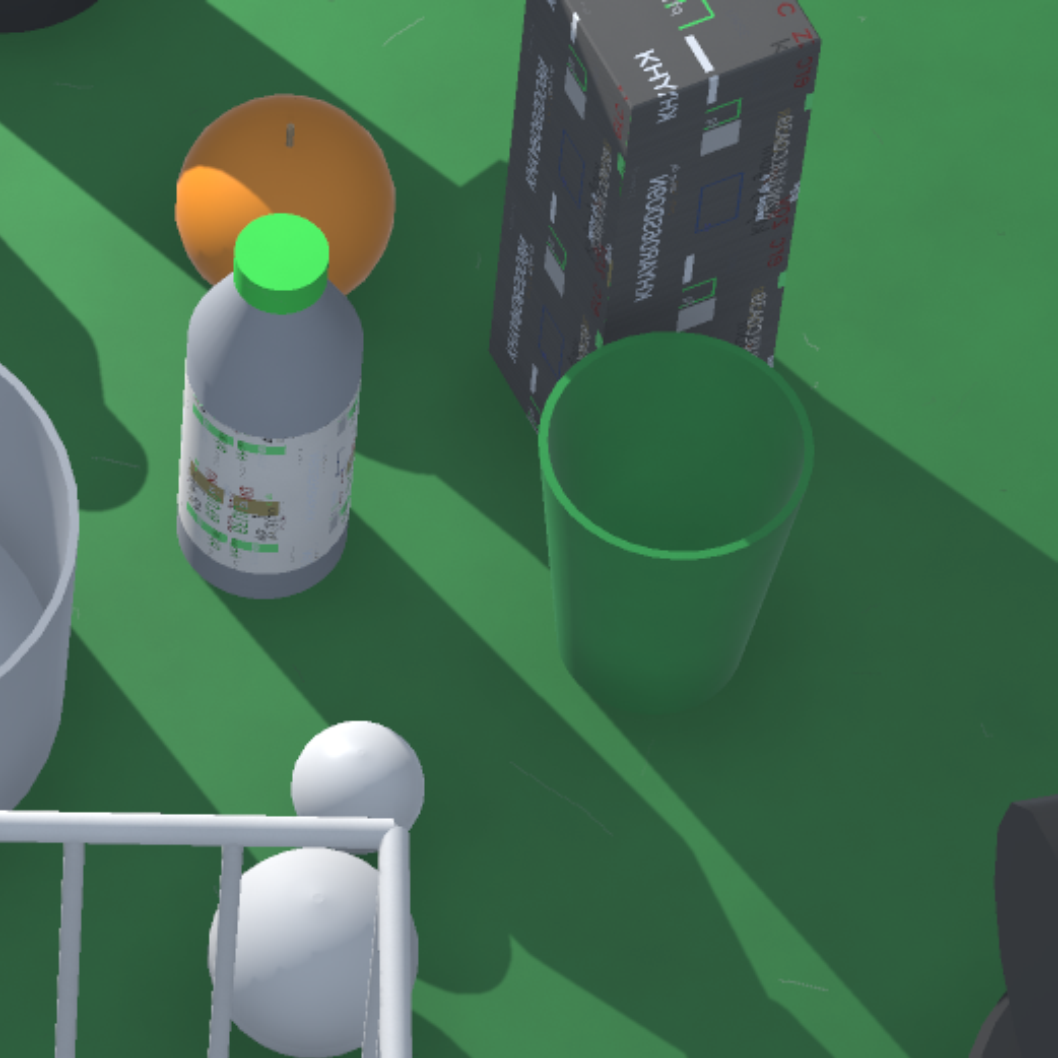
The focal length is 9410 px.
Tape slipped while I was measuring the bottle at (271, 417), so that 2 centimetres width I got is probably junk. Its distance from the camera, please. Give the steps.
Actual size ≈ 5.5 cm
Edge pixels: (183, 399), (355, 412)
Apparent size = √((355 - 183)² + (412 - 399)²) = 172 px
Distance = focal length · actual size / apparent size = 9410 · 5.5 / 172 = 300.9 cm
